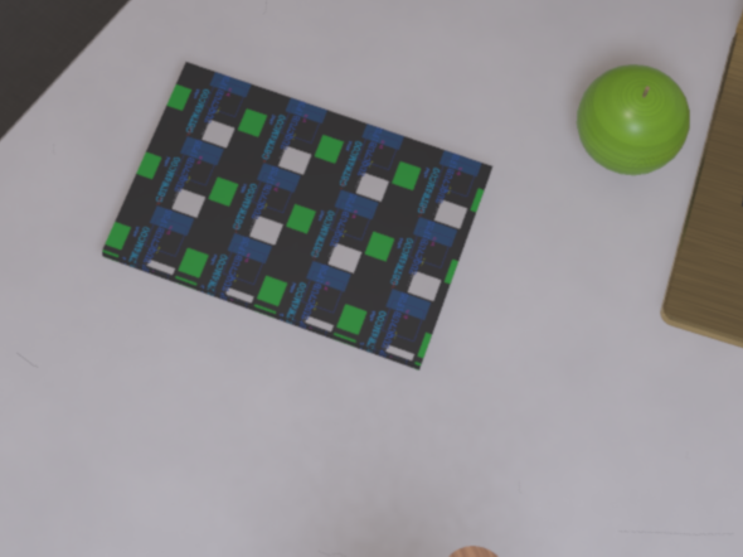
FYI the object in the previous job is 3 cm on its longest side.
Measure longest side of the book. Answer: About 21 cm
